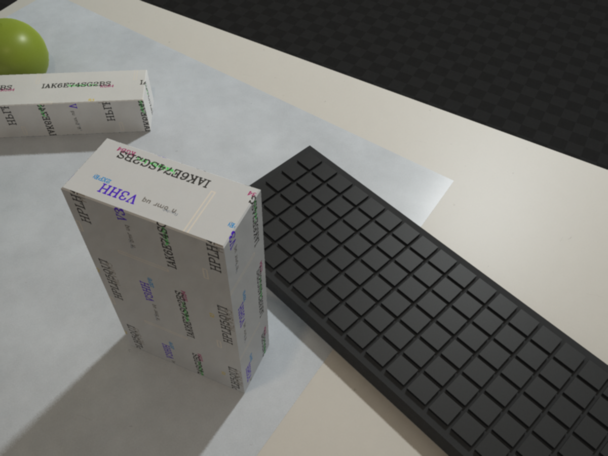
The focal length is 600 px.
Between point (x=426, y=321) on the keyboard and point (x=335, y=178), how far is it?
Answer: 15.6 cm
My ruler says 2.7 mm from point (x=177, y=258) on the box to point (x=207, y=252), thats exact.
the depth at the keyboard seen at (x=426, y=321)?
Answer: 44.1 cm
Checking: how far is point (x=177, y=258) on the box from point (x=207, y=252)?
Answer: It looks closer to 2.7 cm, so I'd double-check that 2.7 mm.
